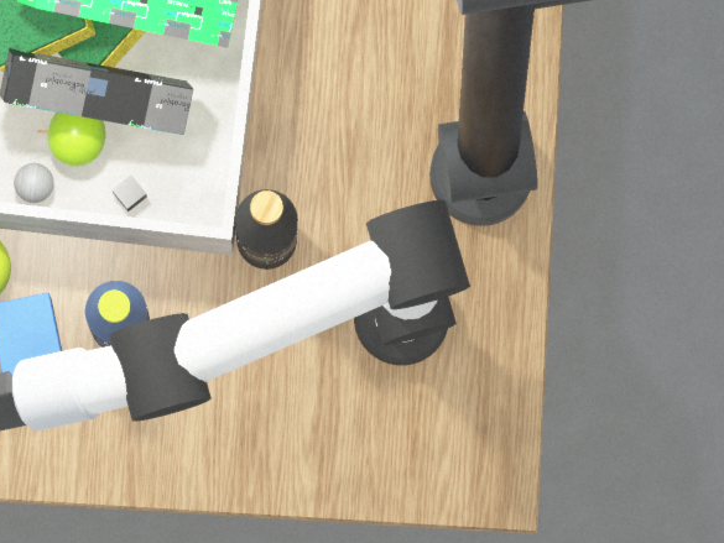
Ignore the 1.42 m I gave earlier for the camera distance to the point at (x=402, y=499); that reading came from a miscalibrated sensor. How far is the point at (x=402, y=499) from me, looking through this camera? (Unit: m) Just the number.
3.9
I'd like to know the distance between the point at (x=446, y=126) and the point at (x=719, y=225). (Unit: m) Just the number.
0.97
